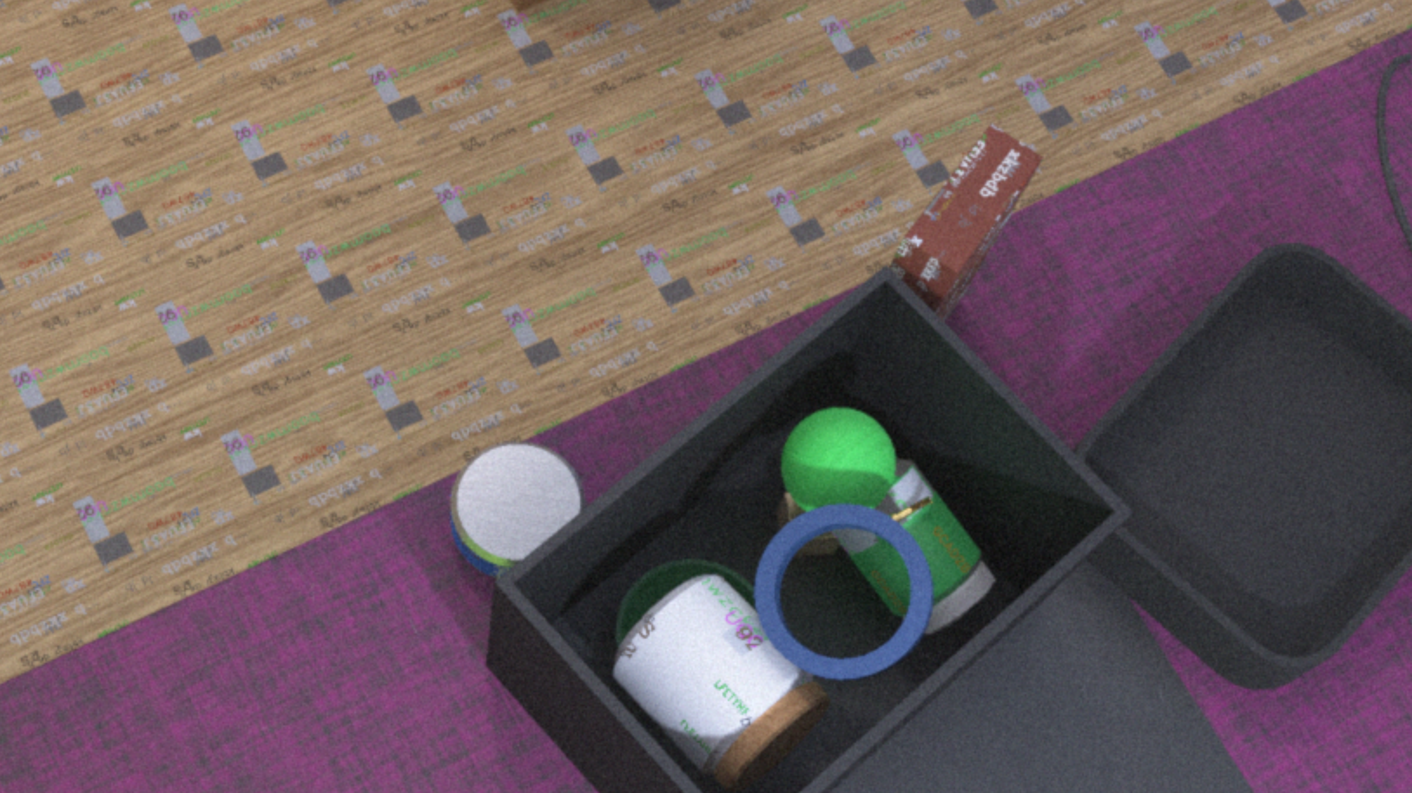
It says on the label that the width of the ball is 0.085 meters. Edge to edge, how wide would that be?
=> From what you told me, 0.085 meters.
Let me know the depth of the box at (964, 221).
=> 1.483 meters from the camera.
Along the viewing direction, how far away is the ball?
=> 1.476 meters from the camera.
